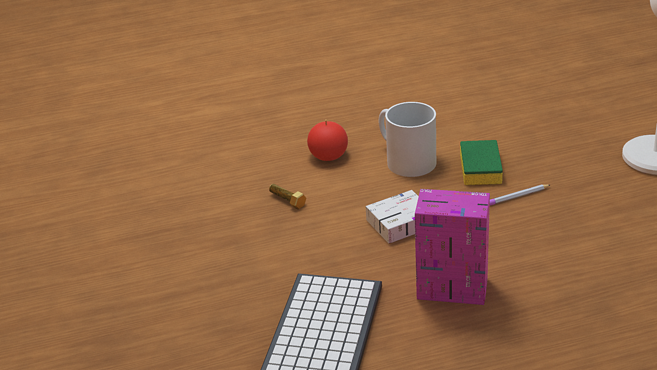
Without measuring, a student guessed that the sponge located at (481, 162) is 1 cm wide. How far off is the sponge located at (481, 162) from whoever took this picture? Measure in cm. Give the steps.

Physical span ≈ 6.7 cm
Opposite edges: (461, 163), (501, 161)
Span in pixels = √((501 − 461)² + (163 − 161)²) = 40 px
Focal length ≈ 980 px
Depth = focal length × physical span ÷ span in pixels = 980 × 6.7 ÷ 40 = 164.2 cm
